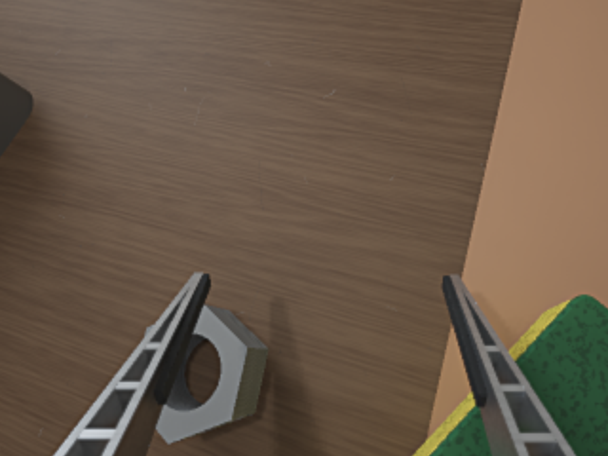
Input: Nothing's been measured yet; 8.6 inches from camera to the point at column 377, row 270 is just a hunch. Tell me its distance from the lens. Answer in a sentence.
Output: The camera sees the point at column 377, row 270 at a depth of 6.8 inches.
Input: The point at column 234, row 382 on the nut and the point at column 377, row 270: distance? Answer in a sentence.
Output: The segment joining the point at column 234, row 382 on the nut and the point at column 377, row 270 has a length of 2.5 inches.
